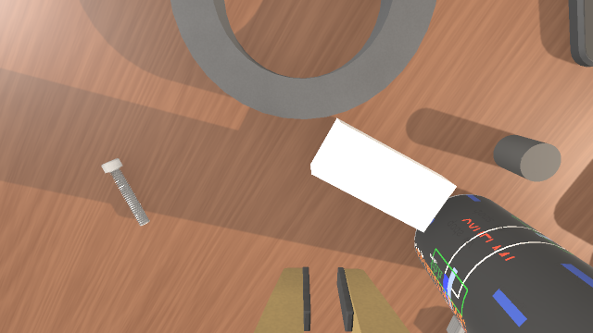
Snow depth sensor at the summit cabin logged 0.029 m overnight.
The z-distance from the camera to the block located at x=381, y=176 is 0.162 m.
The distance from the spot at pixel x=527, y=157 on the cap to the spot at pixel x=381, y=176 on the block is 0.068 m.
